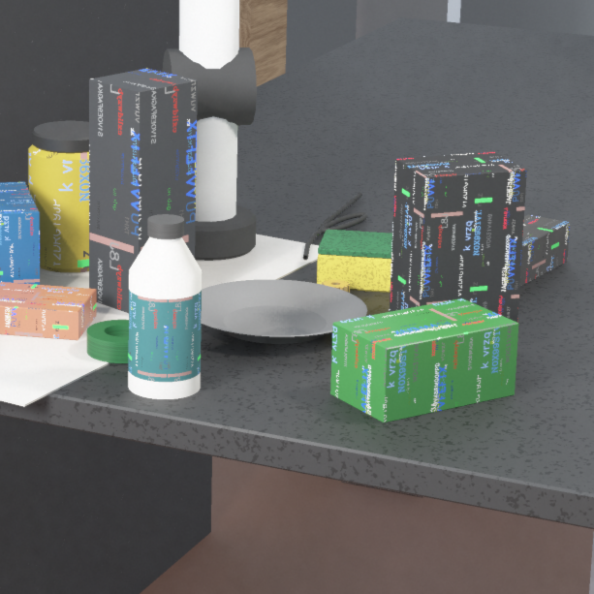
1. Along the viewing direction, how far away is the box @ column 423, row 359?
1.8m.
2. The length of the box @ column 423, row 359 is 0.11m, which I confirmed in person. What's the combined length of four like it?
0.44m.
